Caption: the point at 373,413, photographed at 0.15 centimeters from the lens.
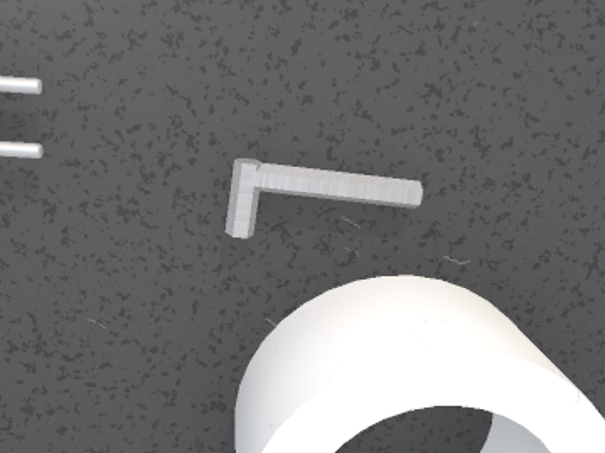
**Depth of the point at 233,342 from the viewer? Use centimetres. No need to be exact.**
21 centimeters.

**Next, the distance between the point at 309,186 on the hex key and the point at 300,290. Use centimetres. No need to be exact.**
4 centimeters.

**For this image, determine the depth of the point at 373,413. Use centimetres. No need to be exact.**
That 0.15 centimeters doesn't fit this picture. I'd estimate 17 centimeters.

